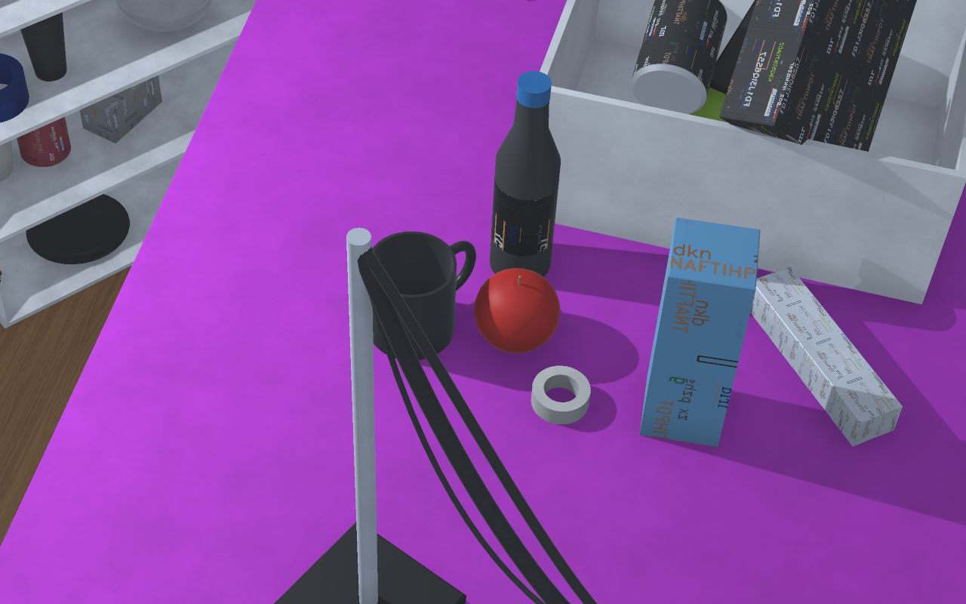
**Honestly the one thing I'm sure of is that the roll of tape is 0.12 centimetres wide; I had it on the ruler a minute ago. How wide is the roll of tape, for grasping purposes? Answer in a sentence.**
0.12 centimetres can't be right. It looks like about 5 centimetres.

